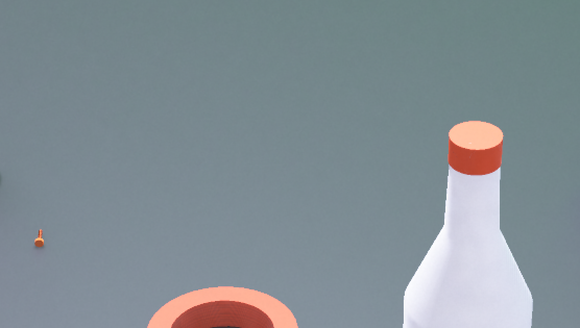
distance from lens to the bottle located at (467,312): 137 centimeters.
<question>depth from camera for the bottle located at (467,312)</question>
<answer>137 centimeters.</answer>
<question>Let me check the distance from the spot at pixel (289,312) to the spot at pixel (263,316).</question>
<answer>Approximately 2.6 centimeters.</answer>
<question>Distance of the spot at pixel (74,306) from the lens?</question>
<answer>Approximately 182.2 centimeters.</answer>
